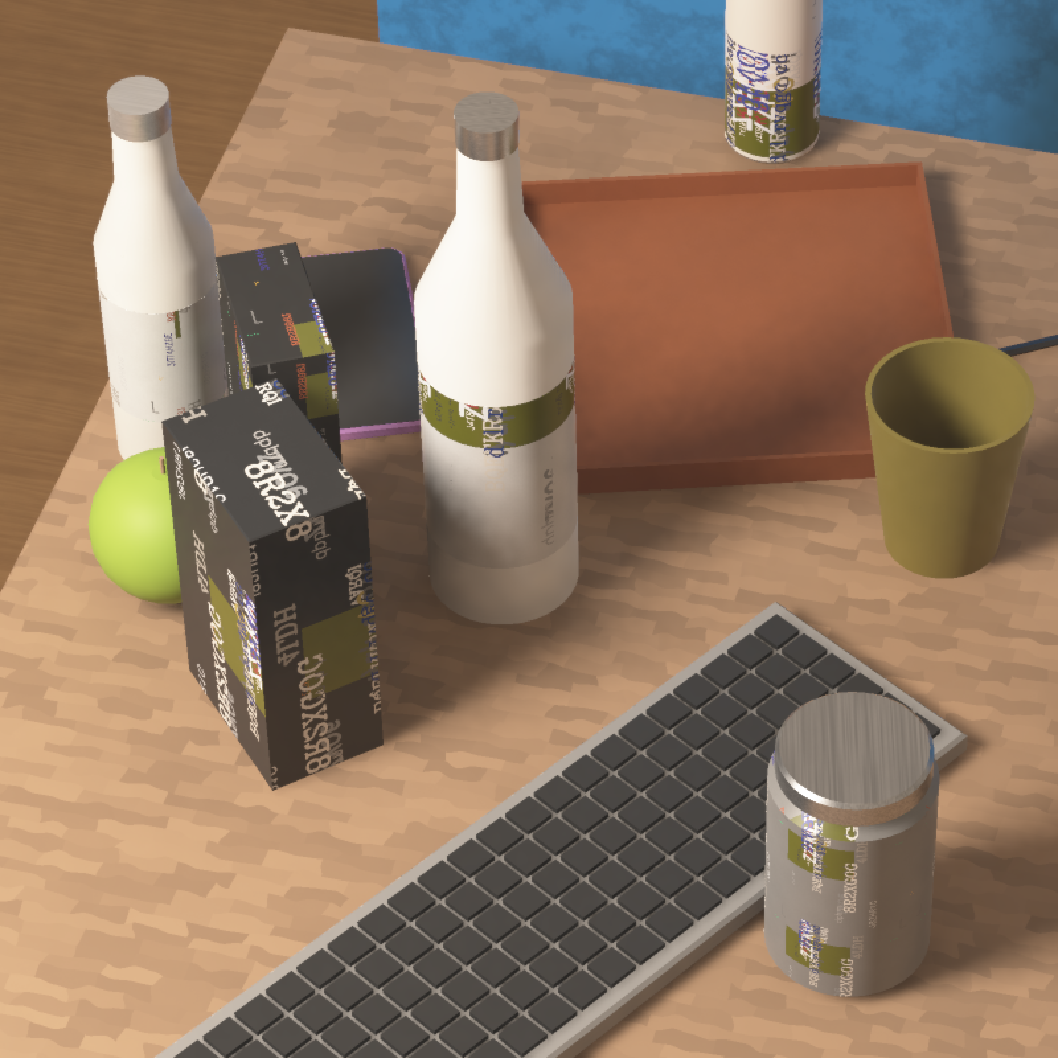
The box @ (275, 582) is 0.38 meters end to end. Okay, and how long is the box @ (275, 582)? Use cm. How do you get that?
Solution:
Actual span = 38.0 cm (given)
There's nothing to calculate: the length is 38.0 cm.
